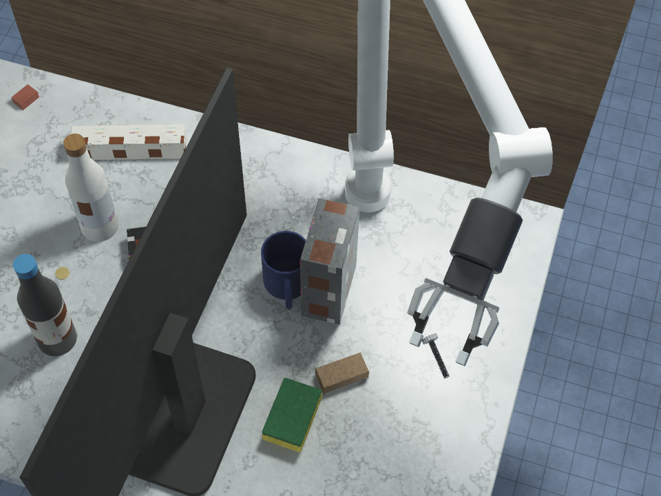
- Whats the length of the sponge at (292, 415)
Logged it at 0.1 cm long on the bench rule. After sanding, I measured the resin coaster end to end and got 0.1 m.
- That 0.1 cm doesn't fit this picture. I'd estimate 0.1 m.
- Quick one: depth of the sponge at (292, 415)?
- Around 1.68 m
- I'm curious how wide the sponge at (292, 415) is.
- Around 0.06 m
